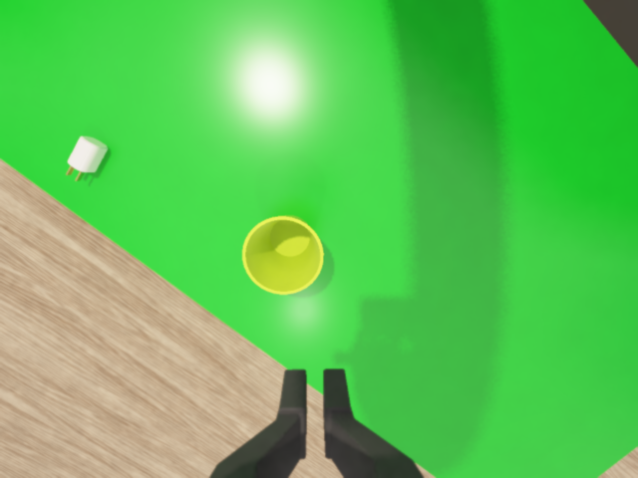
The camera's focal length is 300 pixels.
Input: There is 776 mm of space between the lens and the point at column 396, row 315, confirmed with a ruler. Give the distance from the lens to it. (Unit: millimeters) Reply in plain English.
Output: The camera sees the point at column 396, row 315 at a depth of 776 mm.
